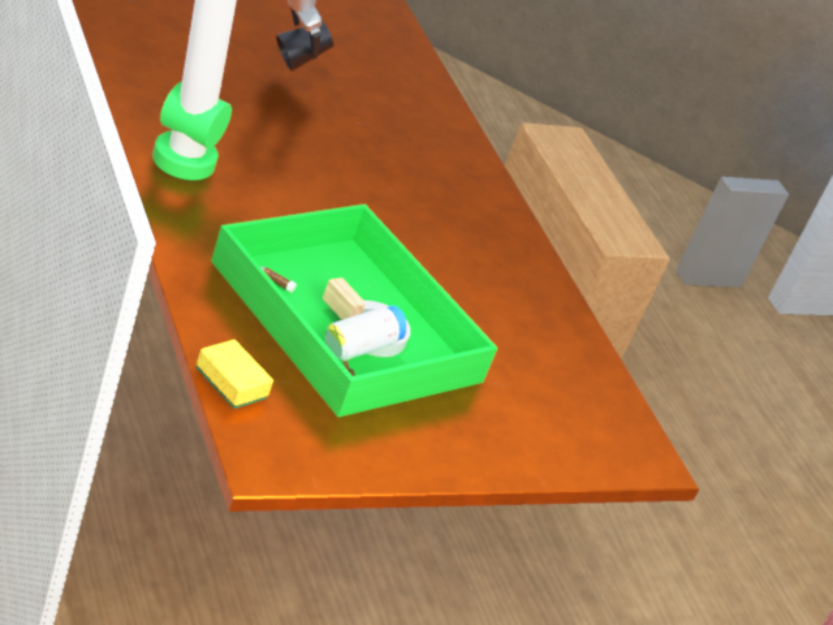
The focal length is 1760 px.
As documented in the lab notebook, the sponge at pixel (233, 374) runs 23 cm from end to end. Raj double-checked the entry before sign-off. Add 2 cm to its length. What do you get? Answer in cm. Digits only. 25
